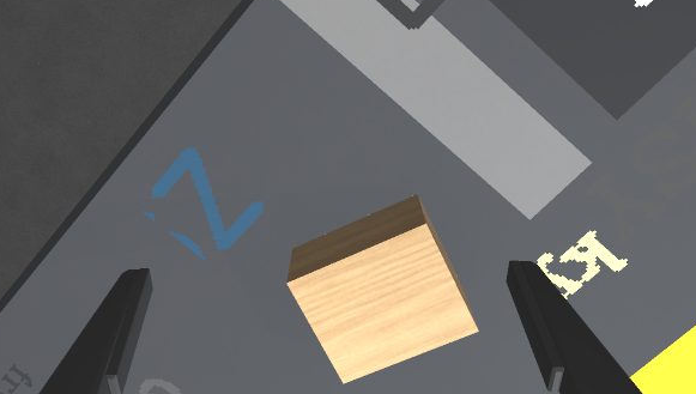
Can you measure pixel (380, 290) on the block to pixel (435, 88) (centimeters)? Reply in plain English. Estimated: 4.1cm.
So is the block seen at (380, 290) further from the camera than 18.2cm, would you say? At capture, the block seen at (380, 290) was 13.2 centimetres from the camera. nope
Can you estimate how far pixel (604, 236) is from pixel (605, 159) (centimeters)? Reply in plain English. Straight line: 1.7cm.
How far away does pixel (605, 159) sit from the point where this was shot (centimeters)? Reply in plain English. The depth is 13.9cm.
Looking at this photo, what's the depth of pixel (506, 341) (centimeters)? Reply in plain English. 15.4cm.
